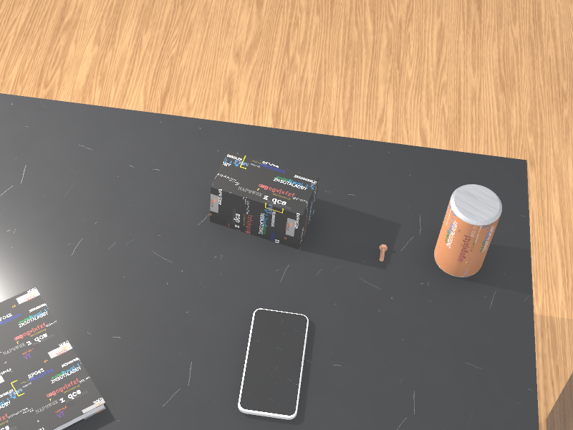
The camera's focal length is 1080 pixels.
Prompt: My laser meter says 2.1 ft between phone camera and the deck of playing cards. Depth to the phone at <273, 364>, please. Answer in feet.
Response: It's about 4.4 ft away.

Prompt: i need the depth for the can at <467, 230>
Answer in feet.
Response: 4.5 ft or so.

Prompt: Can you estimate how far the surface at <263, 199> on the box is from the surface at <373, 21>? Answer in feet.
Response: 5.2 ft

